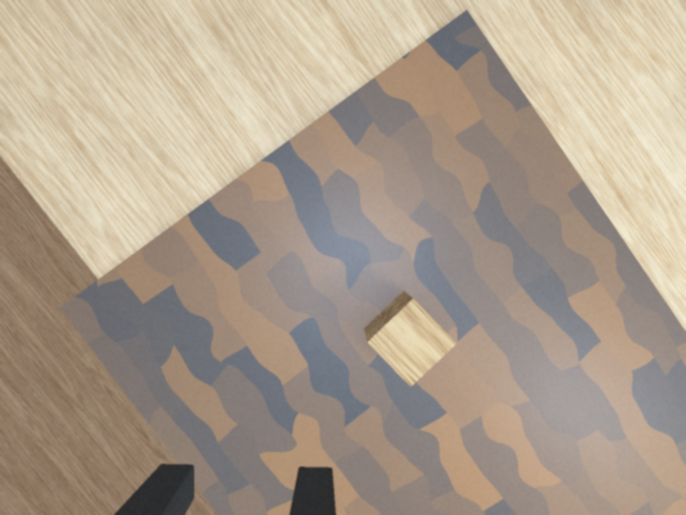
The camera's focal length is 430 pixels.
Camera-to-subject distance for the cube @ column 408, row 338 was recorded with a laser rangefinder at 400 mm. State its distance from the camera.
400 mm.

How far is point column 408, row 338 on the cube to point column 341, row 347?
89 mm.

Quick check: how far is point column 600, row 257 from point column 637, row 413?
175 mm.

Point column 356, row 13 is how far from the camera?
444 mm.

